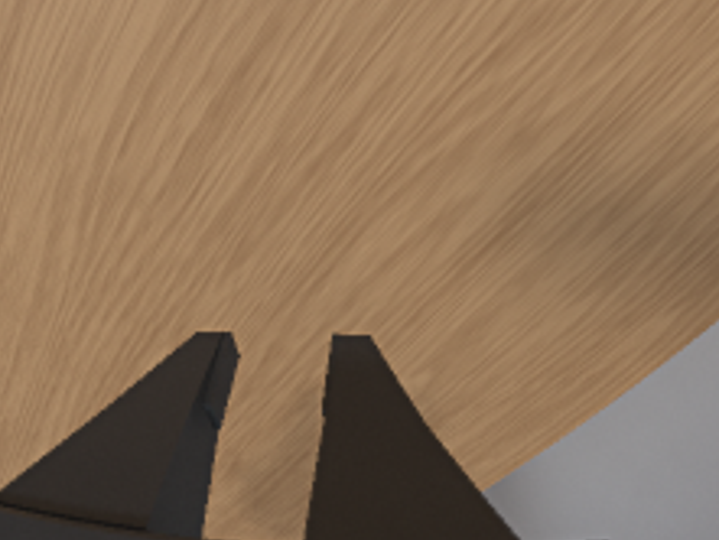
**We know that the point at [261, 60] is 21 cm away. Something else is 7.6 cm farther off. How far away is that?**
That would be 28.6 cm.

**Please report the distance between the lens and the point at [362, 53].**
20.5 cm.

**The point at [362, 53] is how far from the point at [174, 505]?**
It comes to 15.4 cm.

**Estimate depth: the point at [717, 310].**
That's 26.1 cm.

